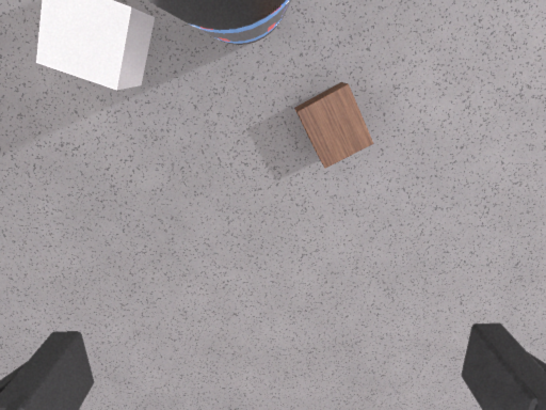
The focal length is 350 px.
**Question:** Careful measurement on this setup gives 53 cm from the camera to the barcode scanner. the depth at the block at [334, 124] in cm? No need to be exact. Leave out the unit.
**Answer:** 24

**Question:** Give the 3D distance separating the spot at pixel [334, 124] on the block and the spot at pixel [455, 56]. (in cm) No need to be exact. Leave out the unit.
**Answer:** 10

